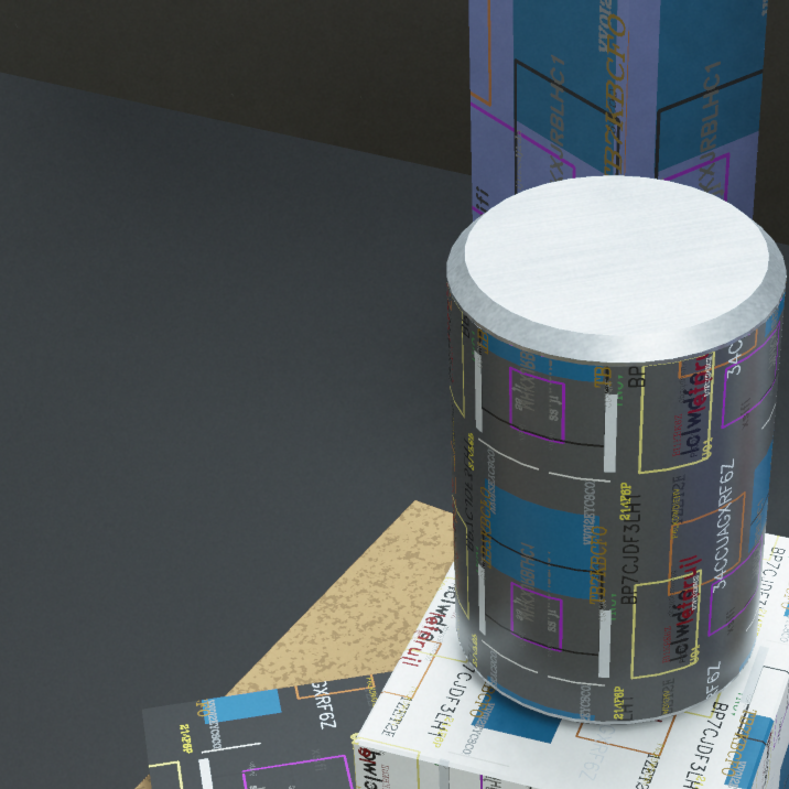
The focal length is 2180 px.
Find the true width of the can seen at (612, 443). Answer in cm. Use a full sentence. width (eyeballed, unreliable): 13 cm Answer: The span of the can seen at (612, 443) from edge to edge is 7.2 cm.
